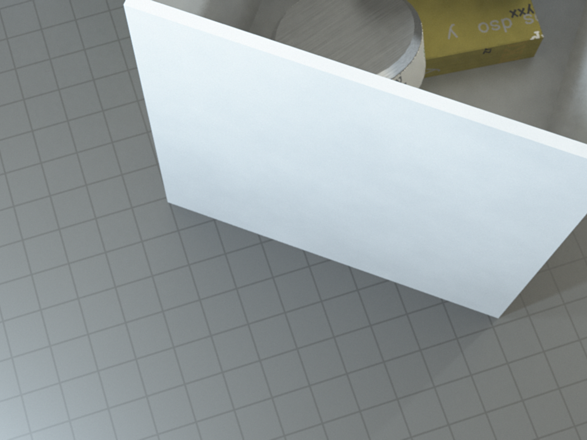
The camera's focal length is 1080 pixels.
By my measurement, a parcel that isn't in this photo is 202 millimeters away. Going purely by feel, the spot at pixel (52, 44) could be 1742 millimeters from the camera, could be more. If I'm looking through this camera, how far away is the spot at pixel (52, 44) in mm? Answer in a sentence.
The distance between the lens and the spot at pixel (52, 44) is 660 millimeters.
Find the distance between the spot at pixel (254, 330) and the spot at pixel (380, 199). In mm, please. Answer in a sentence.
A string stretched from the spot at pixel (254, 330) to the spot at pixel (380, 199) would measure 132 millimeters.
